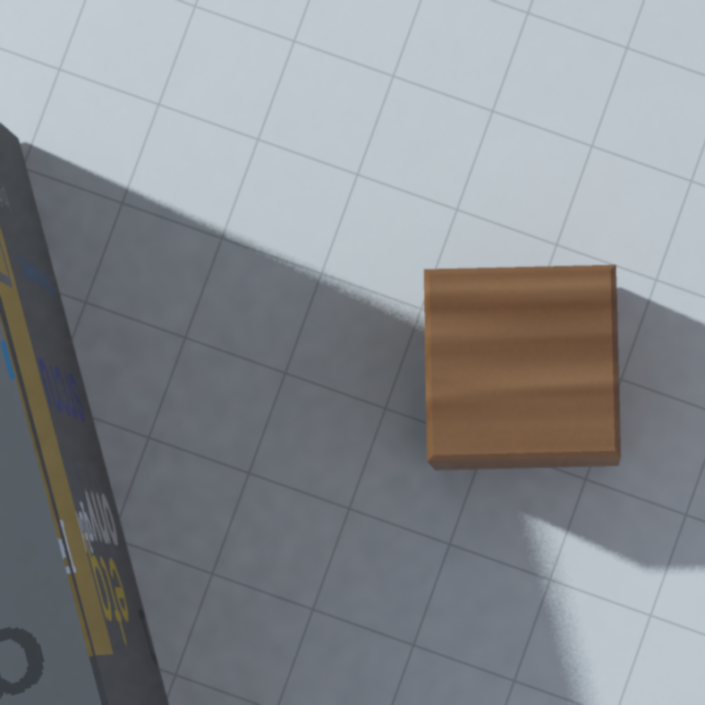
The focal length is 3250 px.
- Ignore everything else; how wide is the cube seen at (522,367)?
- 2.8 cm
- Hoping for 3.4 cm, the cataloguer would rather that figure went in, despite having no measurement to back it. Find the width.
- 2.8 cm
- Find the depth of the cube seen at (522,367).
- 47.8 cm
